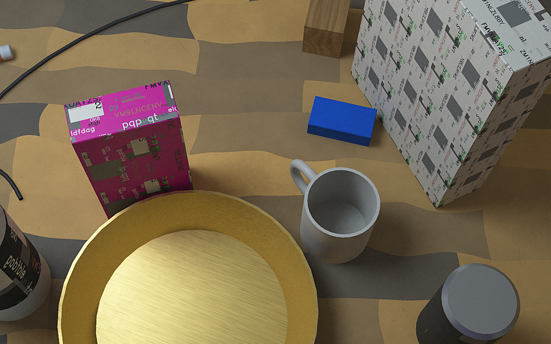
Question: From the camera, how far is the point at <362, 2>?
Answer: 90.9 cm

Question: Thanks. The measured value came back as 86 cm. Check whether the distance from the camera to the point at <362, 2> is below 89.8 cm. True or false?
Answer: True

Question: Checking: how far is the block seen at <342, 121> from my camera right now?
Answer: 77.1 cm

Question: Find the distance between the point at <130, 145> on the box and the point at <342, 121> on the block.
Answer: 24.2 cm

